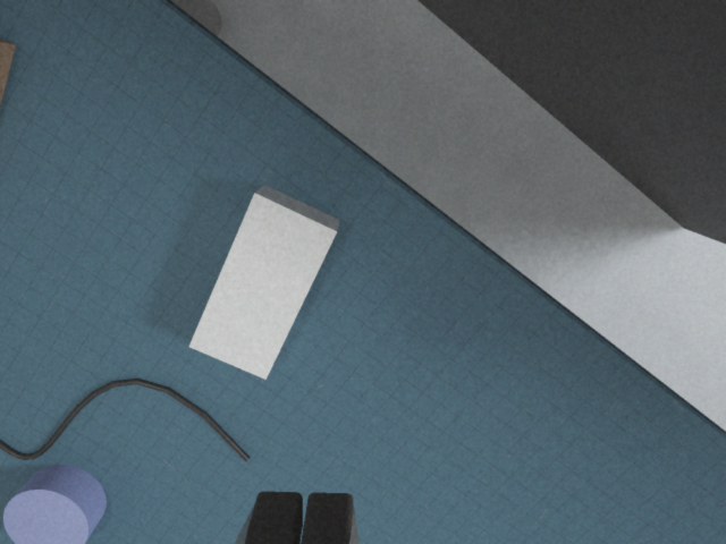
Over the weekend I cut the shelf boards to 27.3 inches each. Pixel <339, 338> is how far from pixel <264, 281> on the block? about 2.6 inches
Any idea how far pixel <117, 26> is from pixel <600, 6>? about 19.6 inches
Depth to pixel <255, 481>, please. about 14.1 inches
